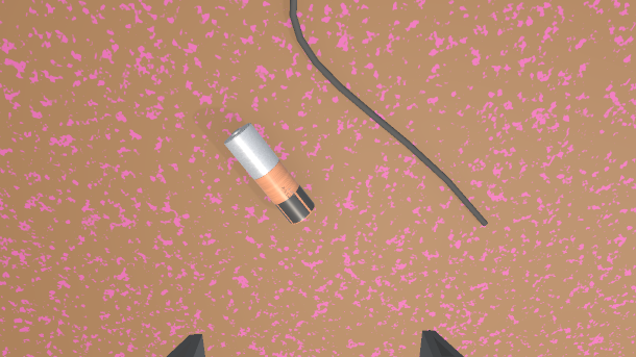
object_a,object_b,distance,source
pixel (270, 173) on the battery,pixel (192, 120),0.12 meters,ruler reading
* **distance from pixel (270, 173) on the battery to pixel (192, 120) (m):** 0.12
